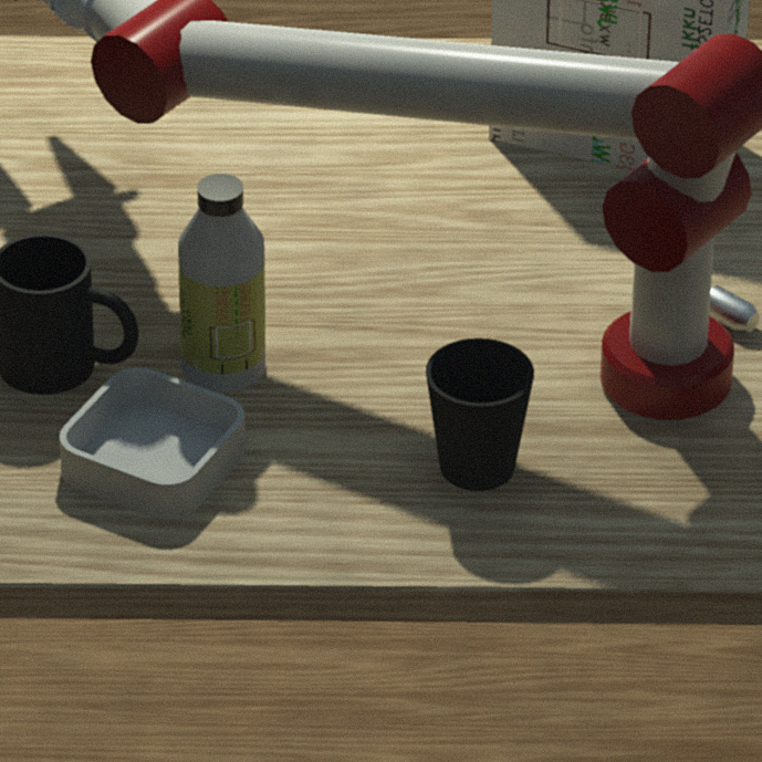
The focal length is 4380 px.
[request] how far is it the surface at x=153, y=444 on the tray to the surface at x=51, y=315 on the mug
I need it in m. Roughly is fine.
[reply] ~0.1 metres
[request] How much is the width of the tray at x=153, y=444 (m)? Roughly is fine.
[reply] ~0.1 metres
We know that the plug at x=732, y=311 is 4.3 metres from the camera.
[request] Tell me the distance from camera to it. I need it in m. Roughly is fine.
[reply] 4.3 metres
